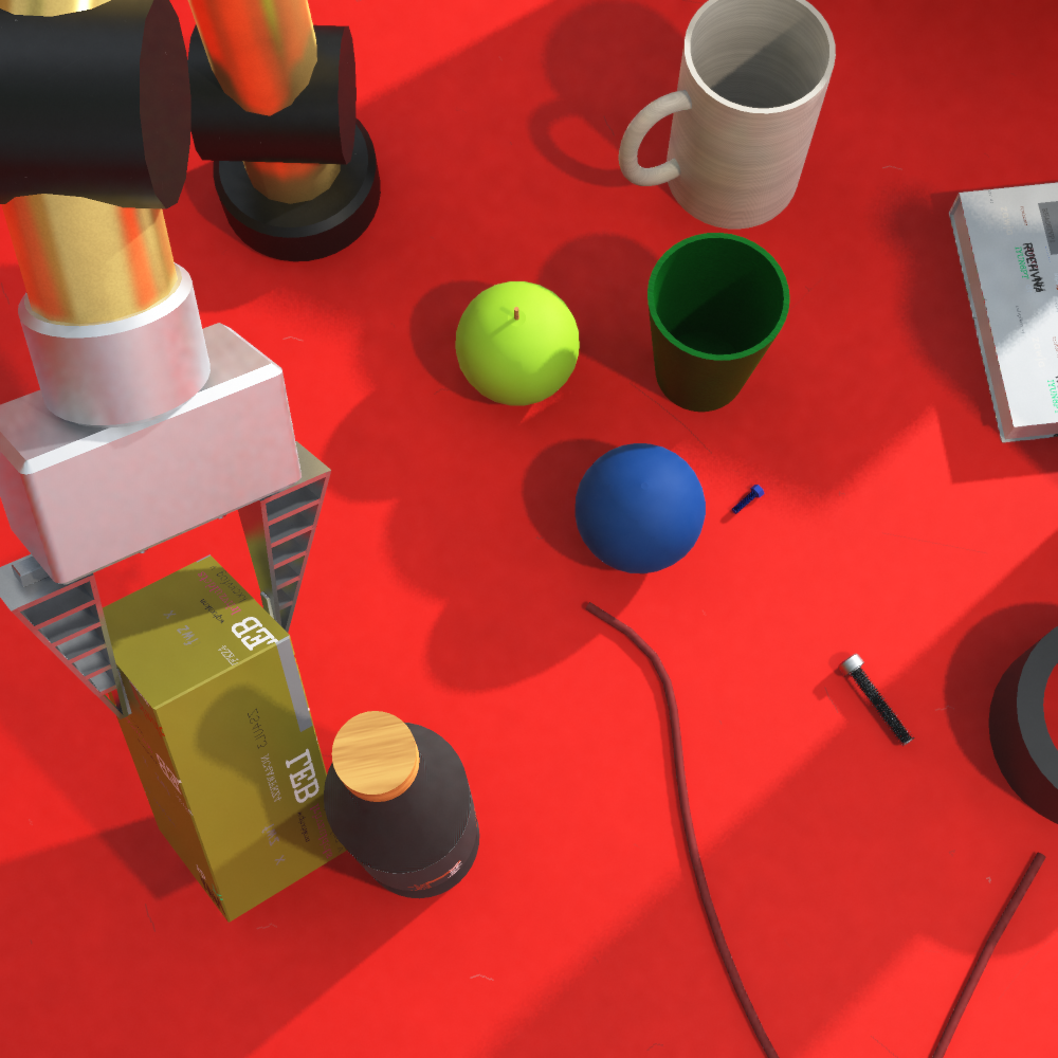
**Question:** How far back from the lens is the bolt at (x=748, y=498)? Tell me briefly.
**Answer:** Estimated at 82 centimetres.

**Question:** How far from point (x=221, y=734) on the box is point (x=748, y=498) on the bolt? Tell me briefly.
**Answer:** My estimate is 32 centimetres.

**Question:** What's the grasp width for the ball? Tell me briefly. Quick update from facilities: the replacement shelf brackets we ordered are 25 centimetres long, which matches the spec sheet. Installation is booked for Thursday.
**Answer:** I'd put it at 6 centimetres.

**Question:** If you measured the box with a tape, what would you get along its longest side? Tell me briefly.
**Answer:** Around 15 centimetres, longest side.

